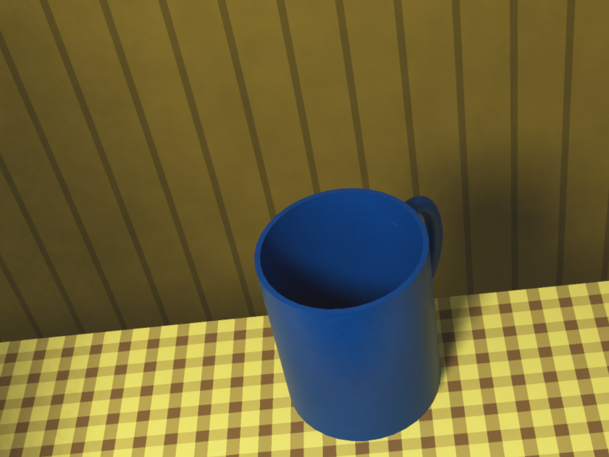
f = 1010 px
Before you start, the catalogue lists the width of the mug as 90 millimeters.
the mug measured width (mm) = 90
